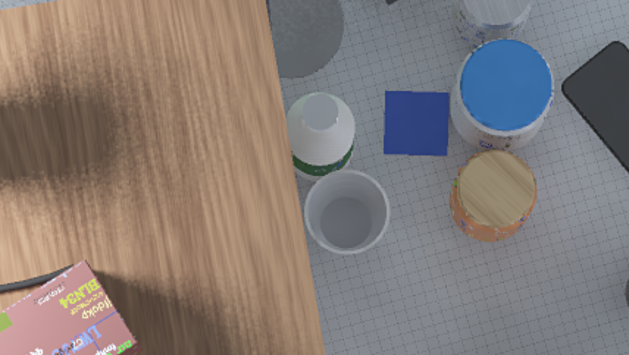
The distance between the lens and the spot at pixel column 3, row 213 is 2.29 m.
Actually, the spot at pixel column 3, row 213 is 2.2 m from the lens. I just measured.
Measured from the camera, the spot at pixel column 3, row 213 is 2.2 m away.
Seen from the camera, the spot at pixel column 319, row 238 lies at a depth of 2.74 m.
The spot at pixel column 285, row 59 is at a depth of 2.83 m.
